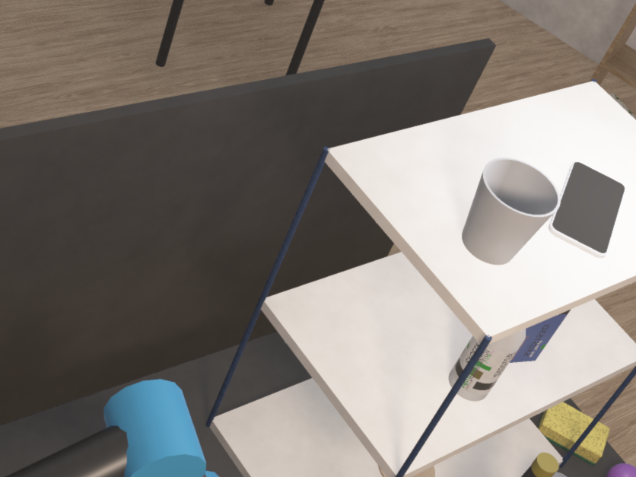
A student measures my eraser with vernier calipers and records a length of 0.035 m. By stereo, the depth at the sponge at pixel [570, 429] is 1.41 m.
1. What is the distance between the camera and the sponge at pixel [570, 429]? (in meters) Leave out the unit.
1.41
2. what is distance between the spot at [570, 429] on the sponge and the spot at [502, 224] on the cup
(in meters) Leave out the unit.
0.55
